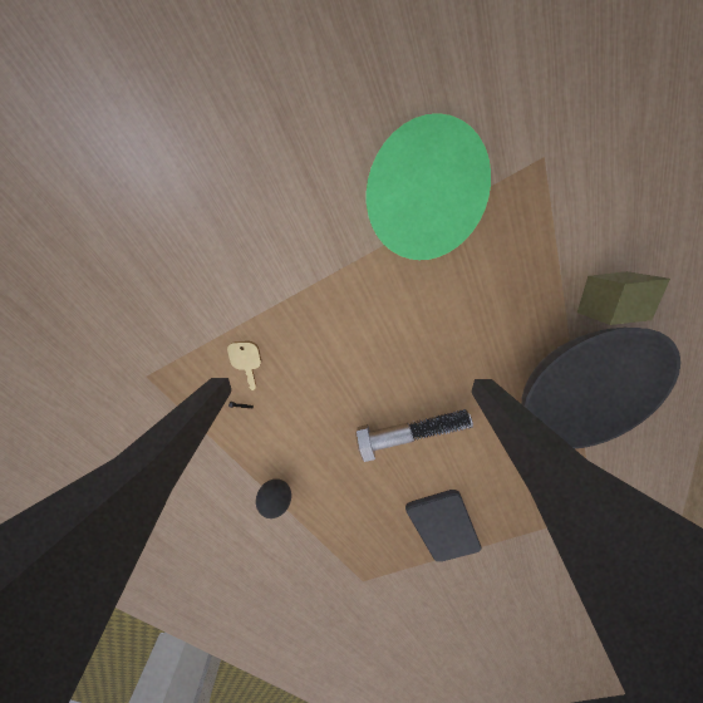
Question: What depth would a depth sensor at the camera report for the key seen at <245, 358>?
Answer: It's roughly 0.23m from the lens.

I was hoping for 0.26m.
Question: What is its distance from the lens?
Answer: The depth is 0.23m.

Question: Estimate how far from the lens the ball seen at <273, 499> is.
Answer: 0.276m or so.

